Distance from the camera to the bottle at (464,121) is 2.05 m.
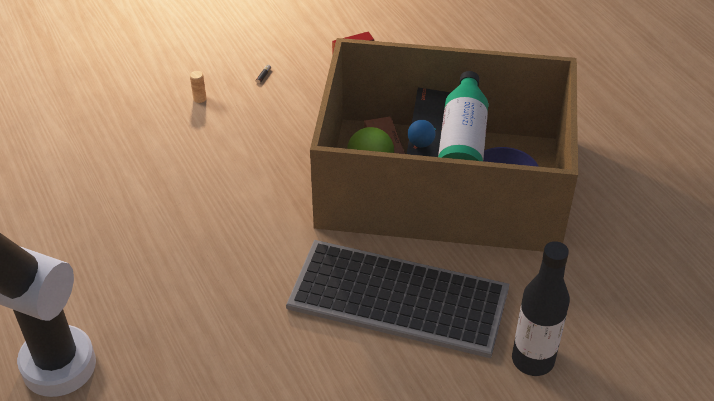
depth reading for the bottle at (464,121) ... 2.05 m.
